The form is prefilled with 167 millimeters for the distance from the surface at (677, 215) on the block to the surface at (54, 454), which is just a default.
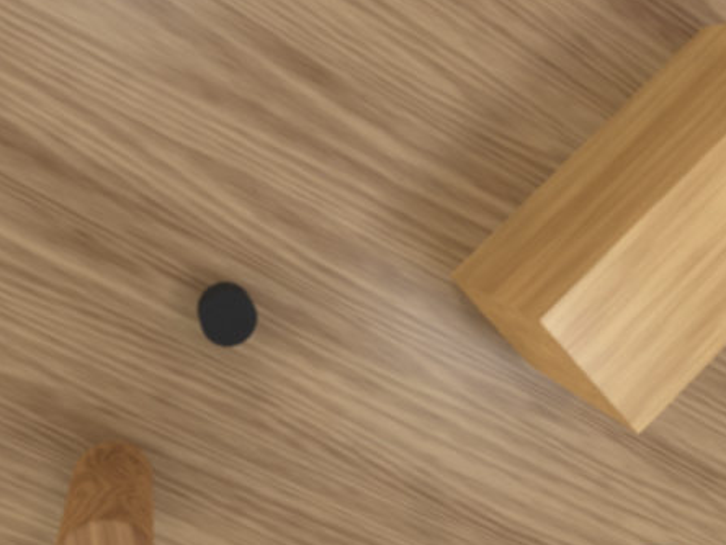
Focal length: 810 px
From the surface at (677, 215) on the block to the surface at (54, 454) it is 209 millimeters.
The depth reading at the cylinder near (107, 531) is 217 millimeters.
